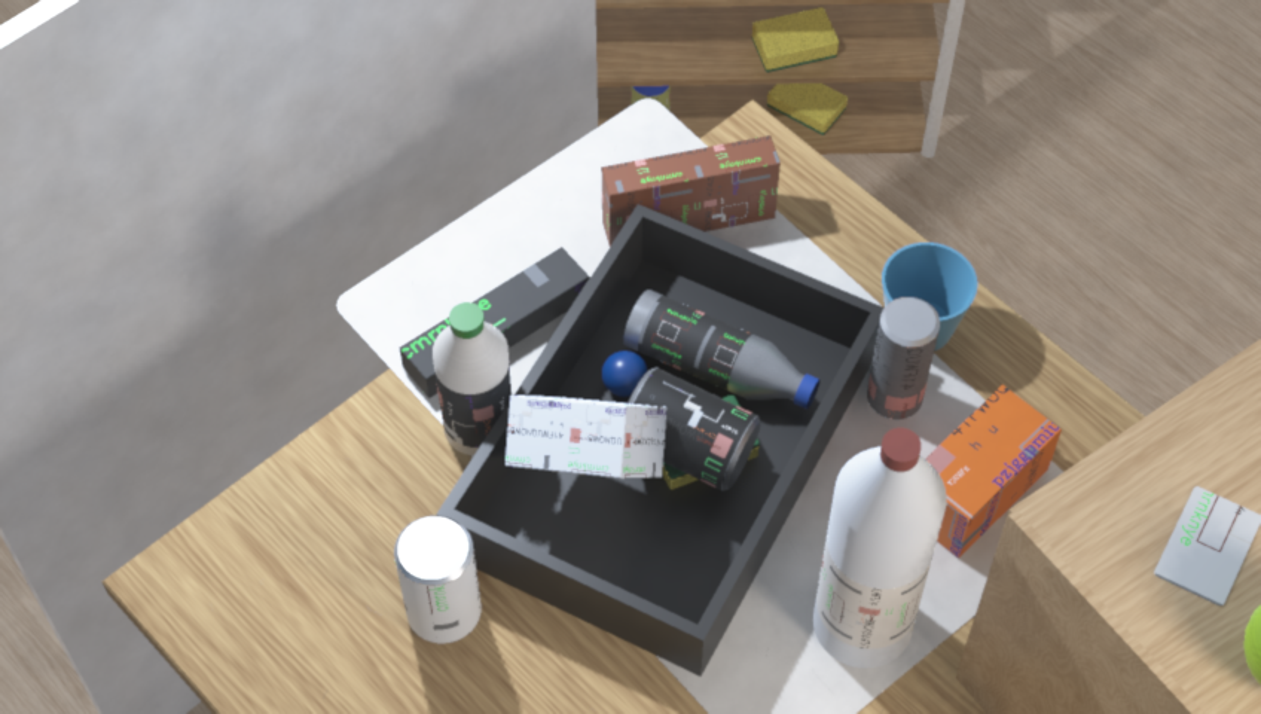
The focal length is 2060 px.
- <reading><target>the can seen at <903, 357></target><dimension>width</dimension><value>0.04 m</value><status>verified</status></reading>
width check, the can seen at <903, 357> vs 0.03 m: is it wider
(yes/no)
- yes
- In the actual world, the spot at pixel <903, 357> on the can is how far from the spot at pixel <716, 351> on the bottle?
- 0.14 m
